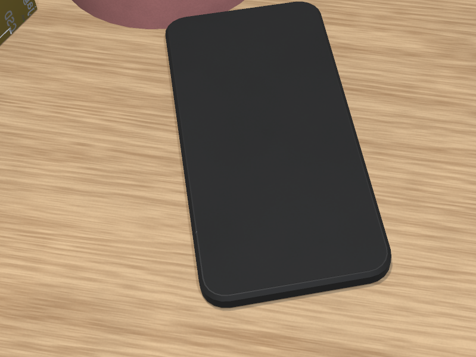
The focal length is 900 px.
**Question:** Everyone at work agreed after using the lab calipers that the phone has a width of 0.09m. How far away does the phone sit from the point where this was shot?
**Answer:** 0.456m.

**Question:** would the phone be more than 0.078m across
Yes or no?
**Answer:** Yes.

